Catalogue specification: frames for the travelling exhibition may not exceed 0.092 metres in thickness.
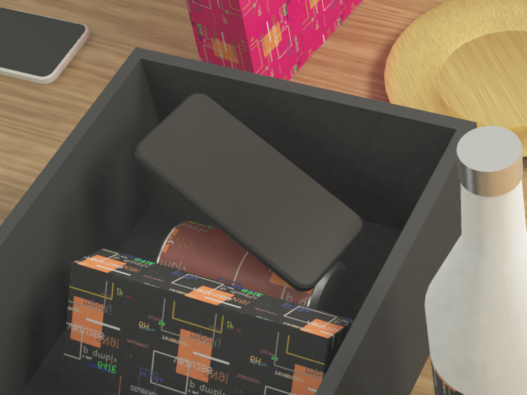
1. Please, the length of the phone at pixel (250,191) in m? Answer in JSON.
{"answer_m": 0.149}
